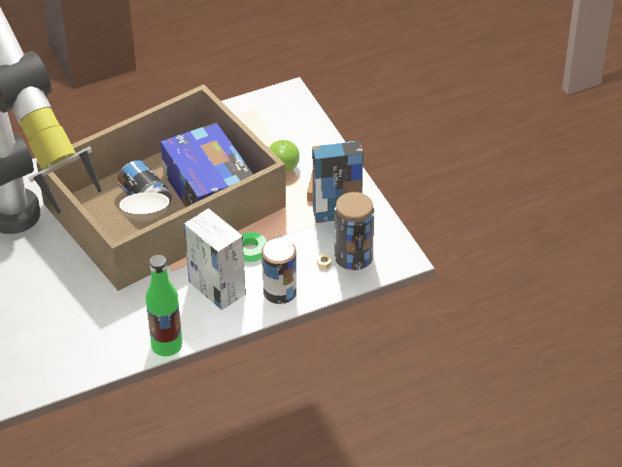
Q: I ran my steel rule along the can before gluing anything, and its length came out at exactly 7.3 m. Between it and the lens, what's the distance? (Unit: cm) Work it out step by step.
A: 7.3 m can't be right, so I'll go by the picture.
Actual size ≈ 13.2 cm
Edge pixels: (278, 238), (280, 303)
Size in pixels = √((280 − 278)² + (303 − 238)²) = 65 px
Focal length ≈ 1690 px
Depth = focal length × actual size / size in pixels = 1690 × 13.2 / 65 = 343.2 cm
